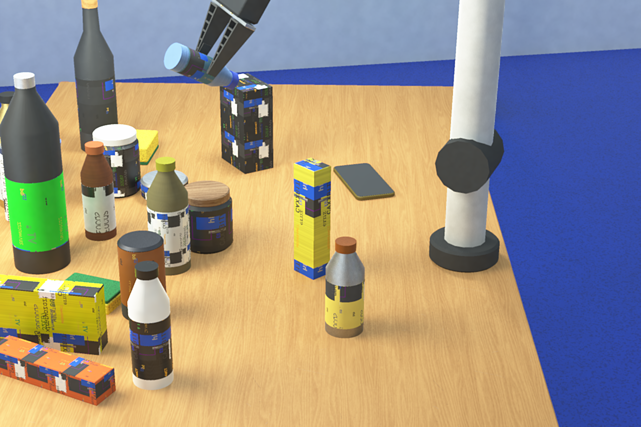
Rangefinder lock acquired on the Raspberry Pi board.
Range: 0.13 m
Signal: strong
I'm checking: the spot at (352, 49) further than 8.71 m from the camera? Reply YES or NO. NO
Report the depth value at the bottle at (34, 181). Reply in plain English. Approximately 1.77 m.
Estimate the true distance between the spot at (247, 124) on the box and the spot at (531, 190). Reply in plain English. About 2.32 m.
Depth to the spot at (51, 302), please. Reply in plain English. Maybe 1.59 m.
